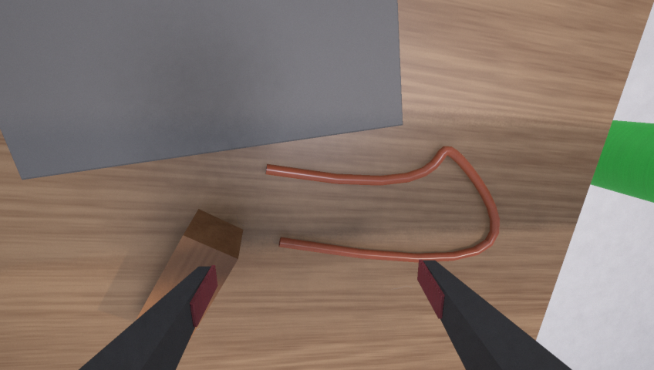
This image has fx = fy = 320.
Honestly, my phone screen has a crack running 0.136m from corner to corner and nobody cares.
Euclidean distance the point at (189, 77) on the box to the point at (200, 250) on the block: 0.09m
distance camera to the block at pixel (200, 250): 0.173m
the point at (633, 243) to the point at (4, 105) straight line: 1.796m
